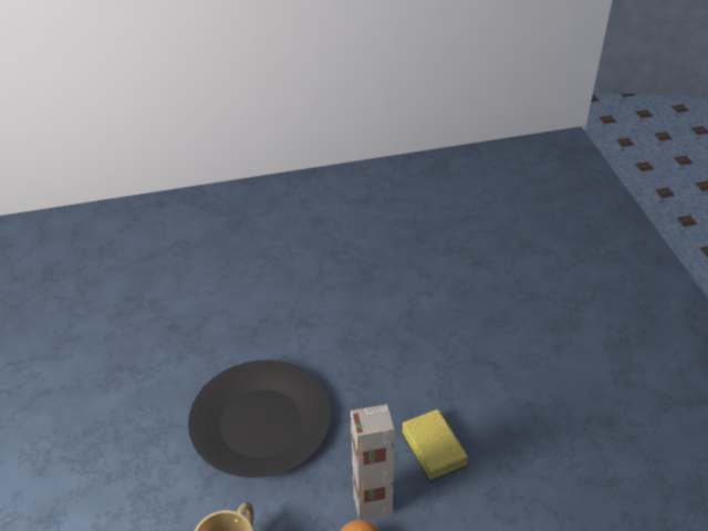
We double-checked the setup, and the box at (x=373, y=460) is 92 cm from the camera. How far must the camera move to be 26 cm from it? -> 66 cm
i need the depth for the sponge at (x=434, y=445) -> 104.8 cm
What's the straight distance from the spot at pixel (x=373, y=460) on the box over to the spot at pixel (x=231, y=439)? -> 24.4 cm
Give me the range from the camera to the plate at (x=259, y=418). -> 110.8 cm
